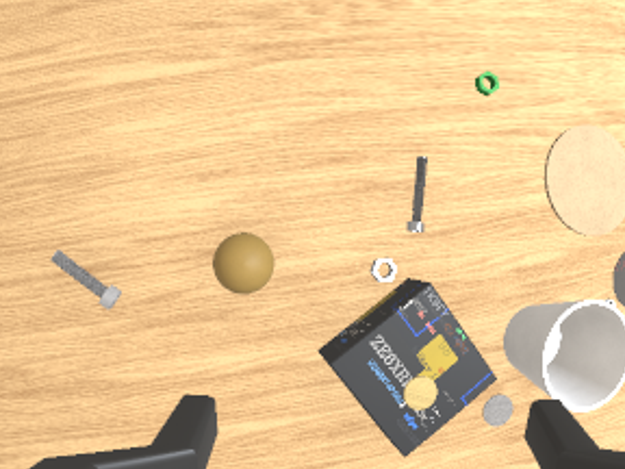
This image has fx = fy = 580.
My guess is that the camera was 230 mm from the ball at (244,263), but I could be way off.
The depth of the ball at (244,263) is 356 mm.
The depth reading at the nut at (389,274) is 406 mm.
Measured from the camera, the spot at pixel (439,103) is 419 mm away.
